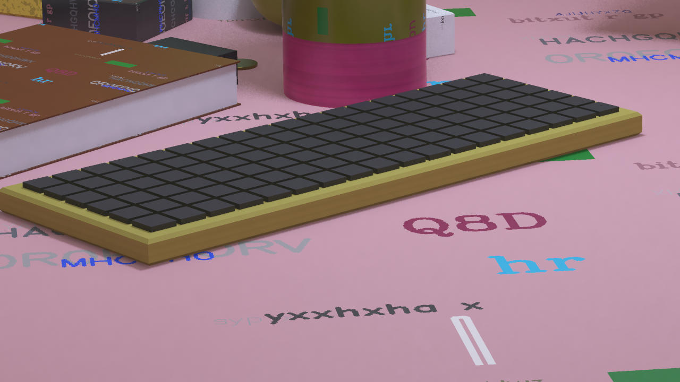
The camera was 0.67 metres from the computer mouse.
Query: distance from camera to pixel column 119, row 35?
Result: 1.86 metres.
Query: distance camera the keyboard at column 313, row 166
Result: Approximately 1.51 metres.
